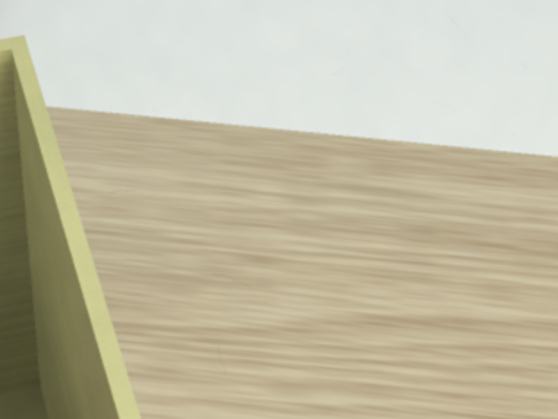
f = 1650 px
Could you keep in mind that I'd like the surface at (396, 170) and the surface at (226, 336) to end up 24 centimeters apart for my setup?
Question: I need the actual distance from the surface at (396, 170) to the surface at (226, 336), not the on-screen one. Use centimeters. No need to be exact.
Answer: Somewhere around 11 centimeters.

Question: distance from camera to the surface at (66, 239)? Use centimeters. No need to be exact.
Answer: I'd say 42 centimeters.

